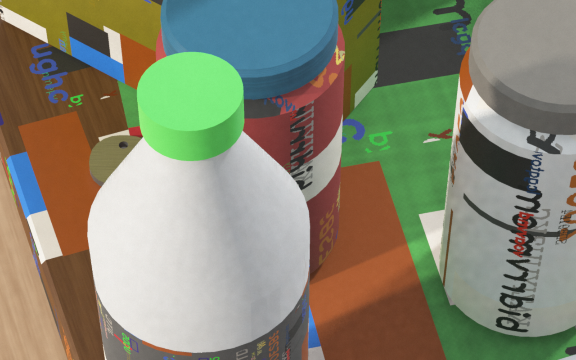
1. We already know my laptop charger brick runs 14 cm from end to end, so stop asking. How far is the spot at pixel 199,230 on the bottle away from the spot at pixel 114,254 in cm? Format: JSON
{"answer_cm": 3.1}
